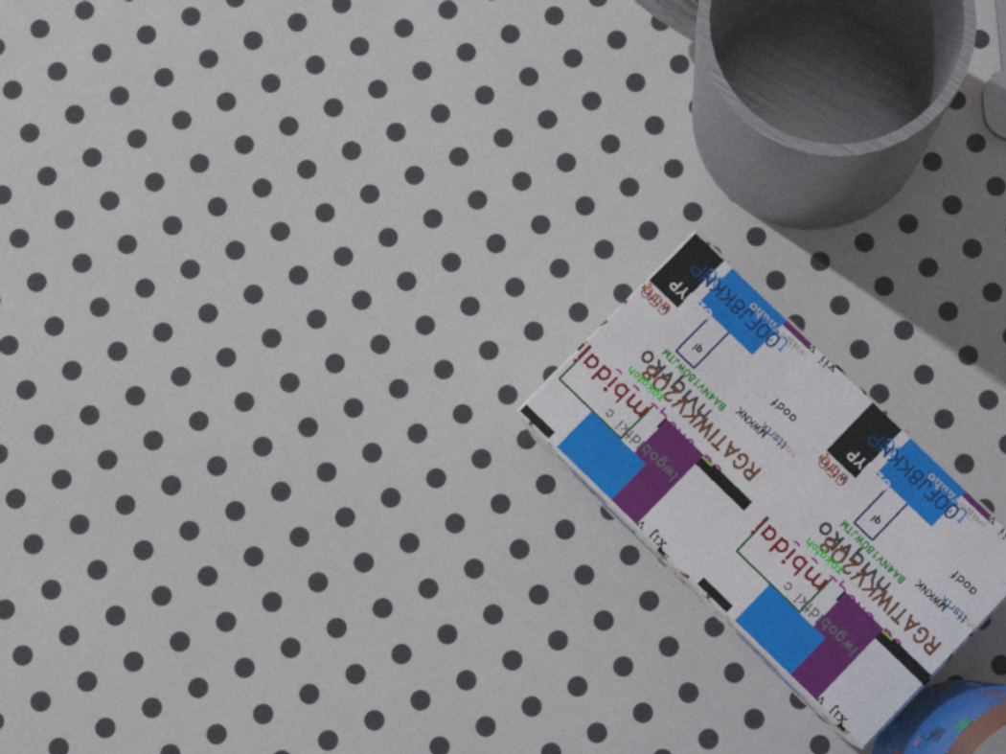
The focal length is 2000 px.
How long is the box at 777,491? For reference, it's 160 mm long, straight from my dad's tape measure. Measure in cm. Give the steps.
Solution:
Physical span = 16.0 cm (given)
There's nothing to calculate: the length is 16.0 cm.
